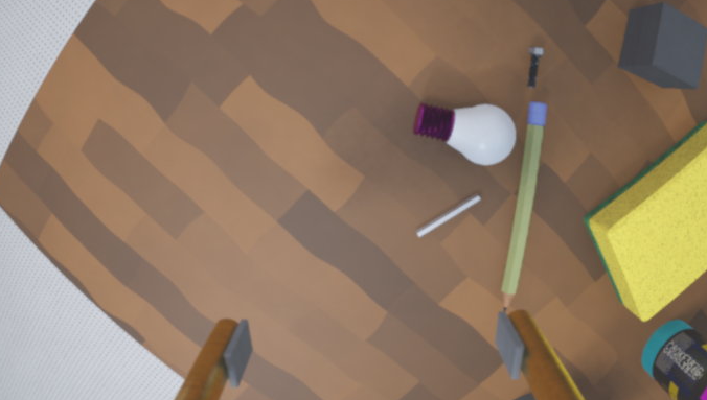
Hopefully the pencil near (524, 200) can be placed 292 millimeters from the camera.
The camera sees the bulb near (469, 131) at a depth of 204 millimeters.
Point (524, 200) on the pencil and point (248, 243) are 154 millimeters apart.
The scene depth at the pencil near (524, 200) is 229 millimeters.
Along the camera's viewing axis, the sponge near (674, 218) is 209 millimeters out.
